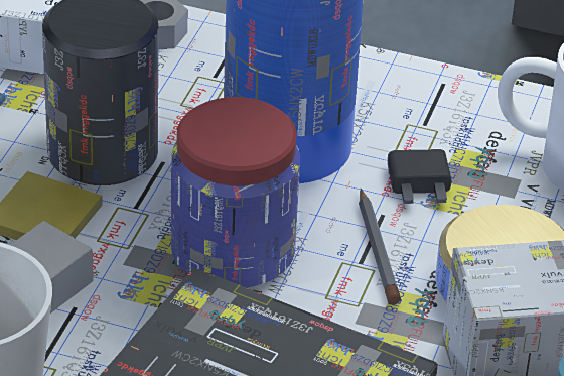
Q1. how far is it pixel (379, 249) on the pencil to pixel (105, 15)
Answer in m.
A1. 0.23 m

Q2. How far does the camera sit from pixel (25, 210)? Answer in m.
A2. 1.37 m

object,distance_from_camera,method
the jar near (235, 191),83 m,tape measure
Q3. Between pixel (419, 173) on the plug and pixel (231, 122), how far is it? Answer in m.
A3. 0.16 m

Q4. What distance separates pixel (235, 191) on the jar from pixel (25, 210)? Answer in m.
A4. 0.17 m

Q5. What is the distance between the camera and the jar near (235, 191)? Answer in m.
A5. 83 m can't be right. It looks like about 1.28 m.

